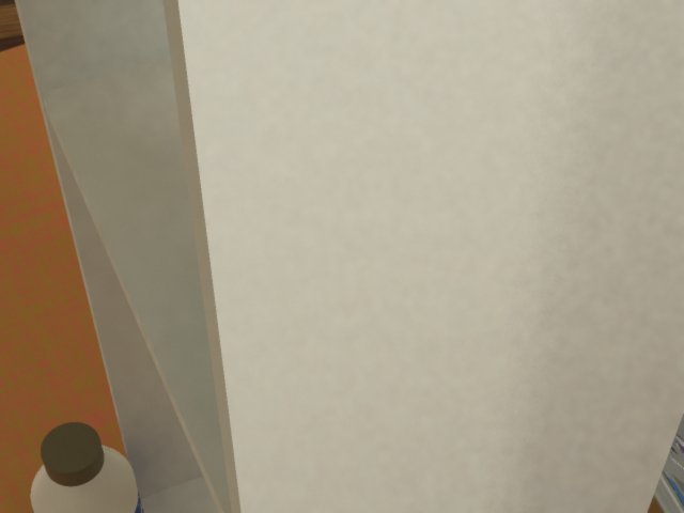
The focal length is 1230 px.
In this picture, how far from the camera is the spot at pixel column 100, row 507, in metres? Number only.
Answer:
0.626
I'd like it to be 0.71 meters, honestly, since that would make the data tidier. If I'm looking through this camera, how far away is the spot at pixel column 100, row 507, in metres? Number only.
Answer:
0.626
